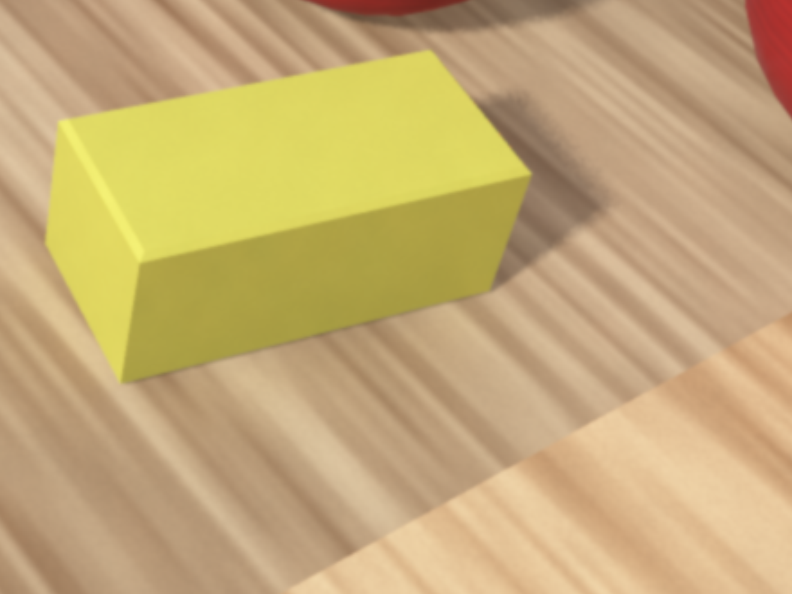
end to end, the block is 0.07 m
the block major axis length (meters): 0.07
